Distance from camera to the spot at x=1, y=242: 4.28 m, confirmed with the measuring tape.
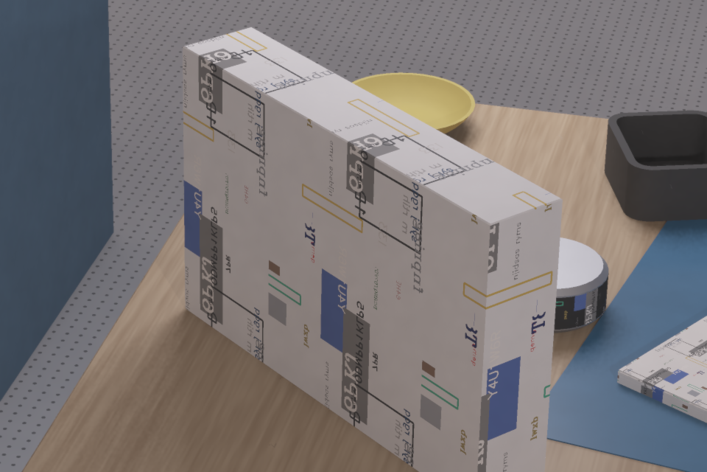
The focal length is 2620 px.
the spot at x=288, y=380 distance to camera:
2.21 m
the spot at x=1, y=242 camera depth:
4.28 m
